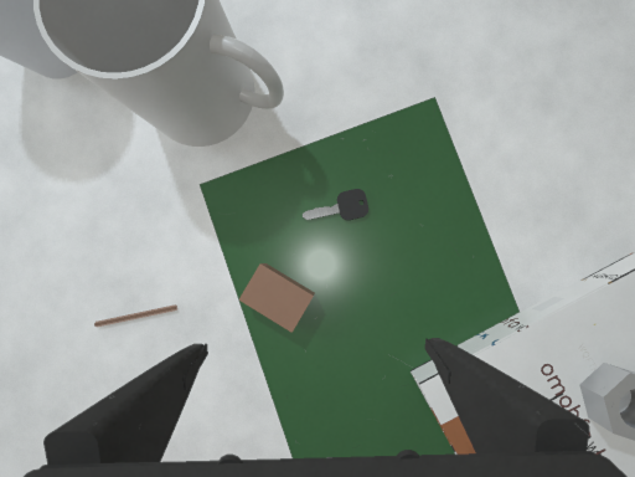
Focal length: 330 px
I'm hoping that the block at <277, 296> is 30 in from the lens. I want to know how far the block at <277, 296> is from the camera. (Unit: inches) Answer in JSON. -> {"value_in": 9.6}
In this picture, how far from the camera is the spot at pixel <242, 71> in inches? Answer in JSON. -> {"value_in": 9.4}
